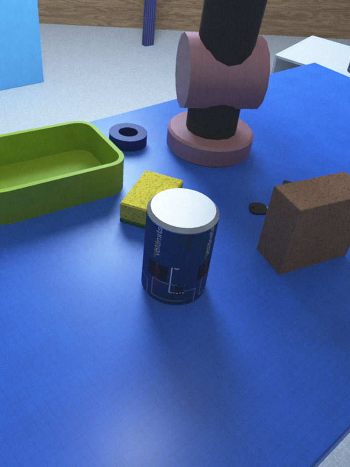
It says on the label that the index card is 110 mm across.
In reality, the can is 71 mm wide.
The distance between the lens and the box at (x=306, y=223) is 528 mm.
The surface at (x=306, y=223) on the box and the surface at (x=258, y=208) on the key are 145 mm apart.
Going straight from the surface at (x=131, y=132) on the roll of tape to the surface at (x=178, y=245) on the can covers 386 mm.
